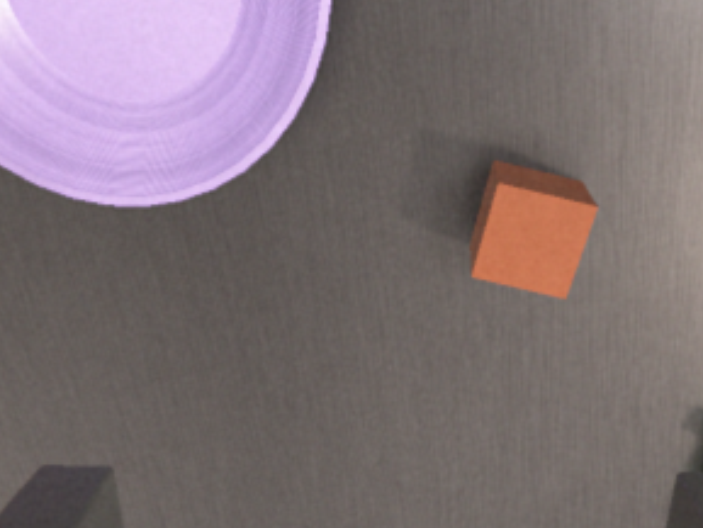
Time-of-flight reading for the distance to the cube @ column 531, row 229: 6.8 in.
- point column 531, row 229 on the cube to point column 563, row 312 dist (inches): 1.6
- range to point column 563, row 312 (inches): 8
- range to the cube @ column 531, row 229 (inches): 6.8
